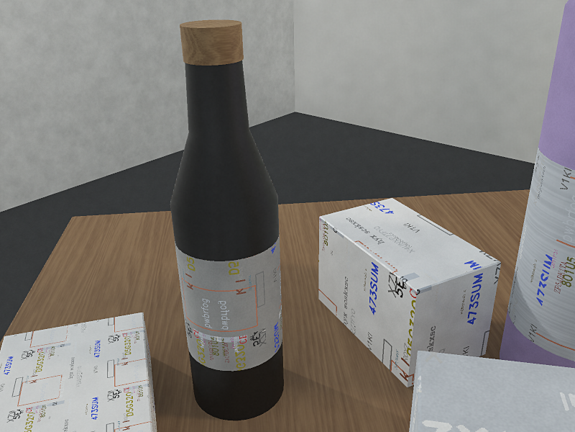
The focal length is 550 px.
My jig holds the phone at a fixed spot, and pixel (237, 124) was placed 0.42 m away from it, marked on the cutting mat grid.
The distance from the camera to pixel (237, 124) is 0.42 m.
